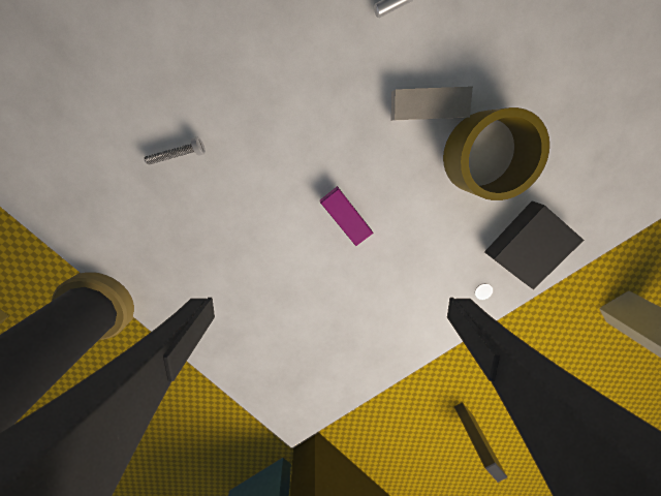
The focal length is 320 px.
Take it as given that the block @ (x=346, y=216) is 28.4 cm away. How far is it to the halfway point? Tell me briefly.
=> That comes to 14.2 cm.
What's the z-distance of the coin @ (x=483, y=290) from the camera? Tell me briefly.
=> In camera coordinates, the coin @ (x=483, y=290) has a depth of 33.2 cm.
